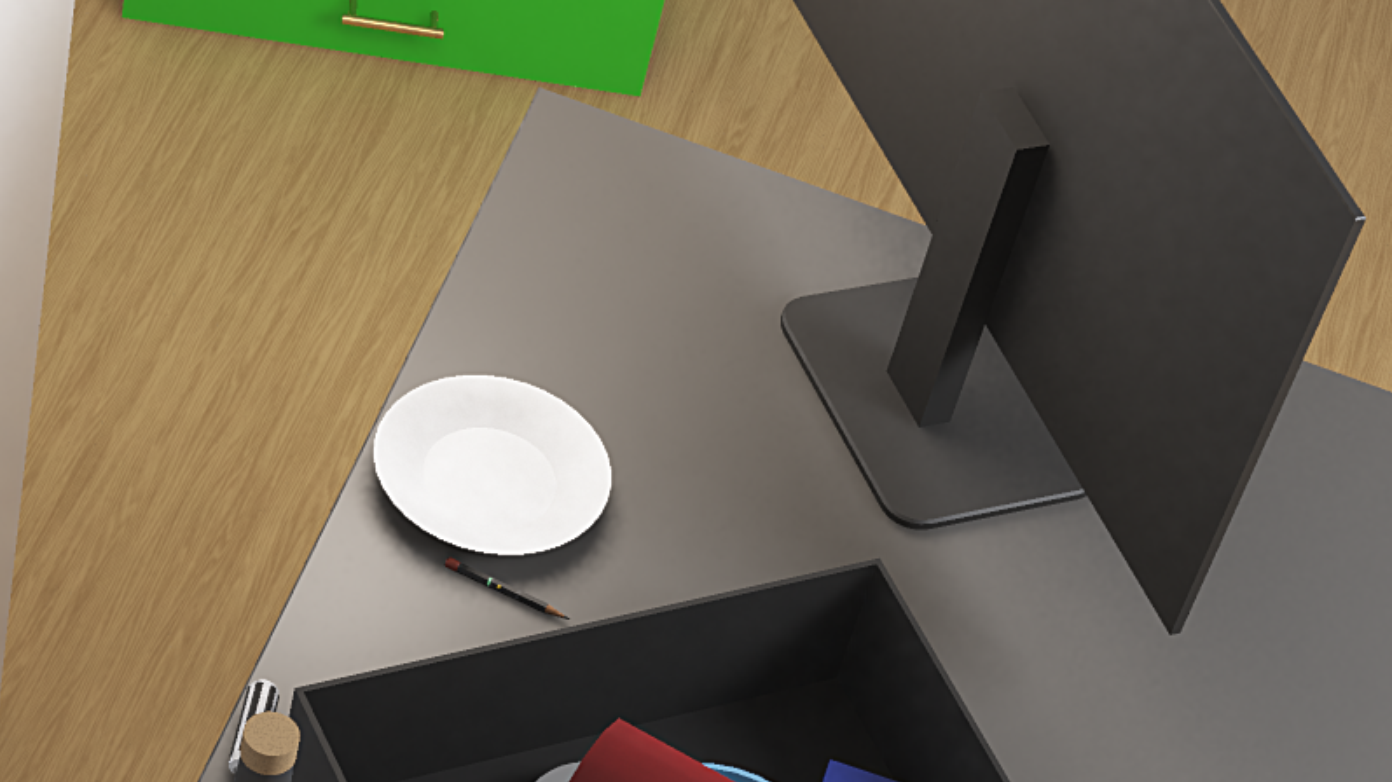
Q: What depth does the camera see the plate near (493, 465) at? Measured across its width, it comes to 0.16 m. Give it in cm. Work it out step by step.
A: Real size ≈ 16.0 cm (your figure)
Endpoints: (375, 435), (608, 493)
Apparent size = √((608 − 375)² + (493 − 435)²) = 240 px
Focal length ≈ 4060 px
Depth = focal length × real size / apparent size = 4060 × 16.0 / 240 = 270.7 cm
